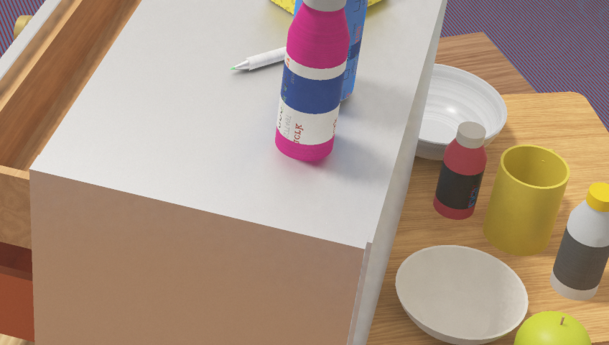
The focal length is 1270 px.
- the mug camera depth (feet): 4.3
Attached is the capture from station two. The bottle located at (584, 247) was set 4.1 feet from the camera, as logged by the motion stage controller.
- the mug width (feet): 0.2
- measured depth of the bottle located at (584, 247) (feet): 4.1
